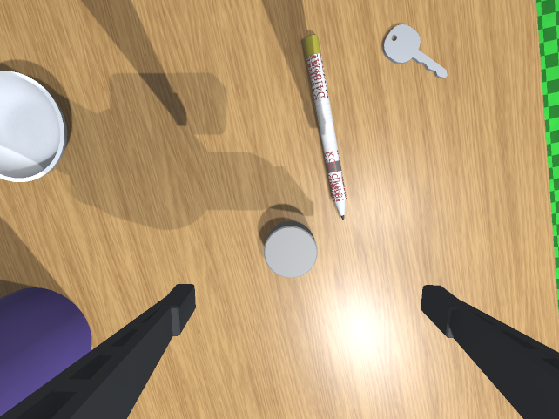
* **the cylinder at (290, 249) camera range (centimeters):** 20.9
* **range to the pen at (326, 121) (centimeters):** 20.6
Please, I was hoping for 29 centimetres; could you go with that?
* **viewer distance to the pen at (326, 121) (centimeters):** 20.6
